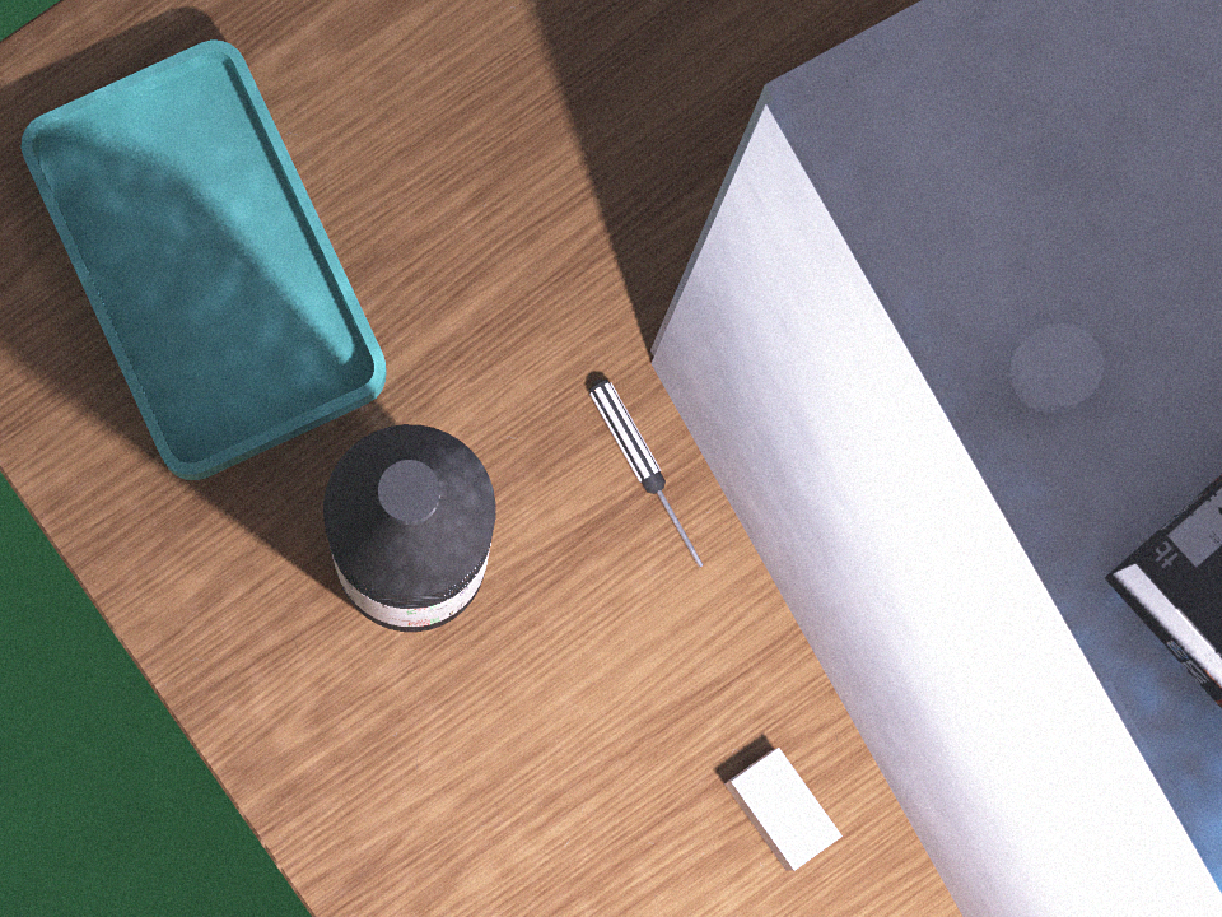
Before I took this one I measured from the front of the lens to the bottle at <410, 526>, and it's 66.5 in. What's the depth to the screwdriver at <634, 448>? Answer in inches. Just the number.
78.9
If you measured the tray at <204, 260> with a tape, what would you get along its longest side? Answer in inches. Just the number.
10.2
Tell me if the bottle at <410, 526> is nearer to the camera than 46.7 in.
Nope
